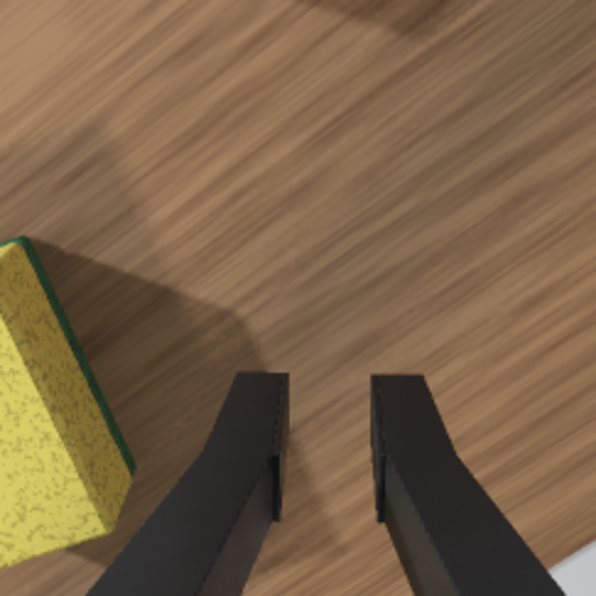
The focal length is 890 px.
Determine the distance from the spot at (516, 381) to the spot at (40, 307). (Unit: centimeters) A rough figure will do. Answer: 15 centimeters
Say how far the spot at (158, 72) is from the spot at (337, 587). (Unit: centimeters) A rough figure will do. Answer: 19 centimeters
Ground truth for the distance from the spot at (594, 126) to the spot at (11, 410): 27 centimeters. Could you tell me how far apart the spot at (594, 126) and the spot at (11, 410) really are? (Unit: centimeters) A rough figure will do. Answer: 27 centimeters
